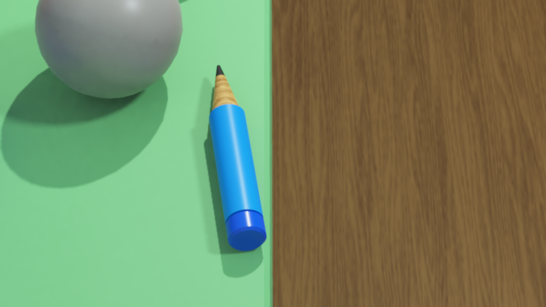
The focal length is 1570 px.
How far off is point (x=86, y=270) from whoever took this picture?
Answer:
About 22.2 inches.
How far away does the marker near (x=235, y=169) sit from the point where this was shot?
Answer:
About 22.6 inches.
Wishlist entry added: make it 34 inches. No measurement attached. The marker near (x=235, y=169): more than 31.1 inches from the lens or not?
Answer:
No.
